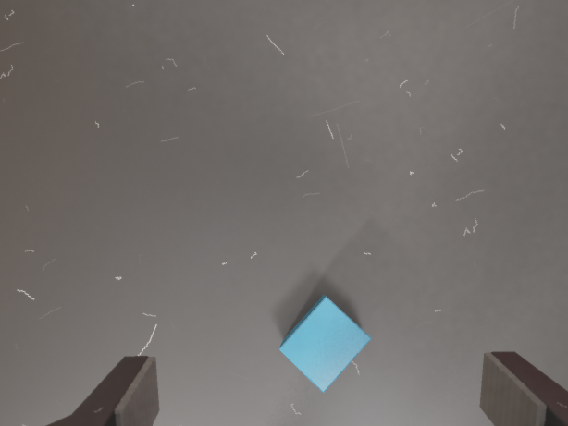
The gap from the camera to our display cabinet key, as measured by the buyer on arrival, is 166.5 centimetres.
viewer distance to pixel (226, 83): 29.2 centimetres.
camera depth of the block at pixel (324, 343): 21.7 centimetres.
